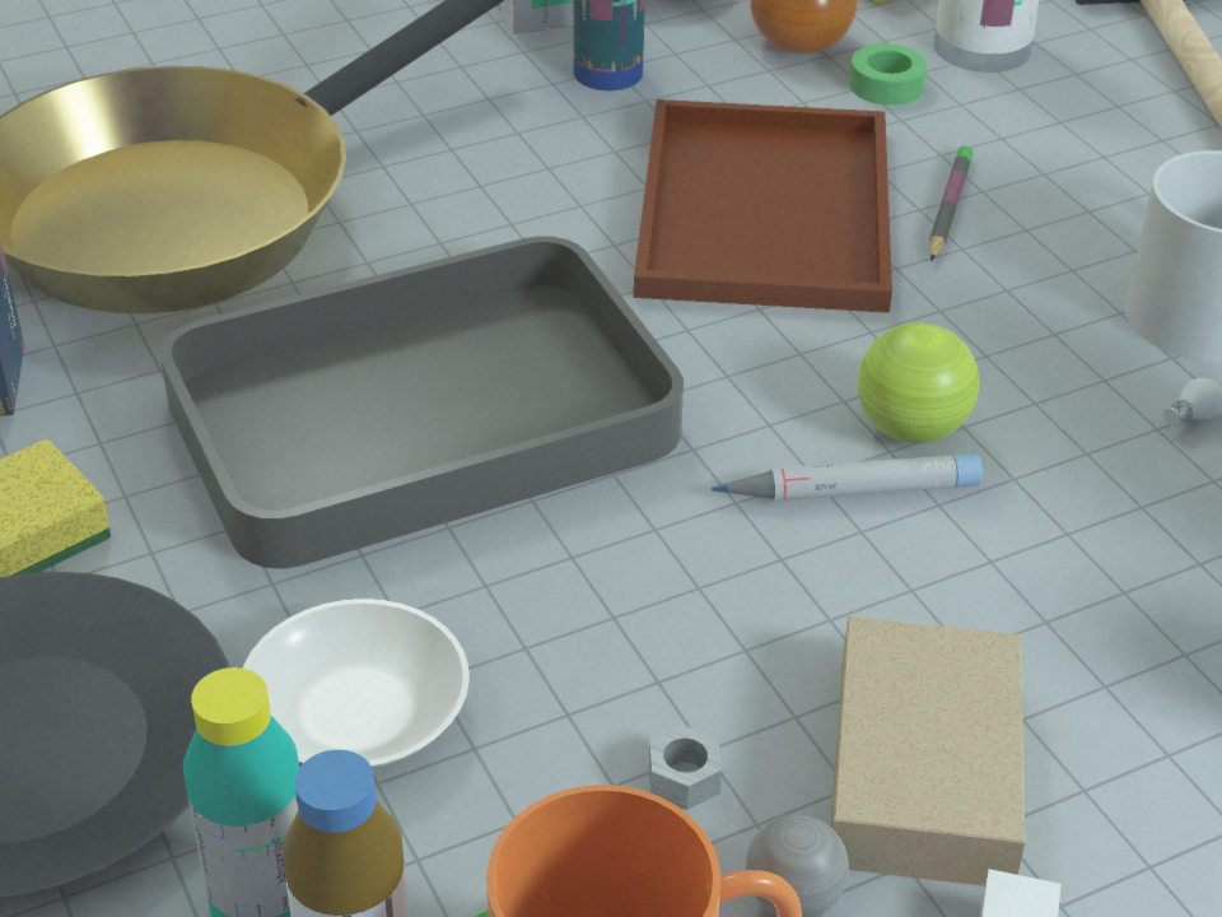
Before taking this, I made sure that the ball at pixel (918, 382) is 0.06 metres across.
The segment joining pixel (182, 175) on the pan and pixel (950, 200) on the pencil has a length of 0.46 metres.
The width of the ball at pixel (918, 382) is 0.06 metres.
